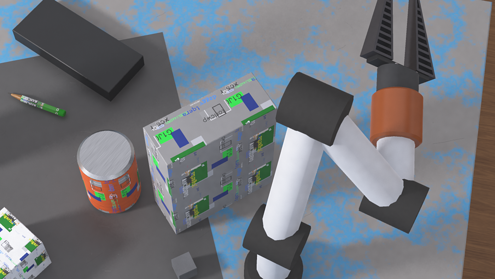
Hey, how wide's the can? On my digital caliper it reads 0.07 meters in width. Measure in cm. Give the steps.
Real size = 7.0 cm (given)
Answer: 7.0 cm
